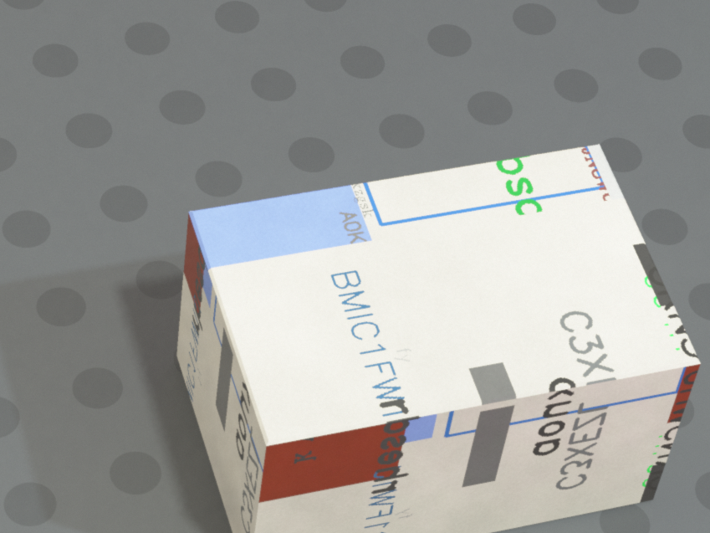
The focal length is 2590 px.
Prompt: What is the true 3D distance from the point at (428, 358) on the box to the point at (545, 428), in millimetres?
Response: About 39 mm

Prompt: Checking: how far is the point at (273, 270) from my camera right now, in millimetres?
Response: About 692 mm

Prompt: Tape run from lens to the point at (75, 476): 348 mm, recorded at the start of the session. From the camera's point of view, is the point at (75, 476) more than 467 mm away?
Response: No

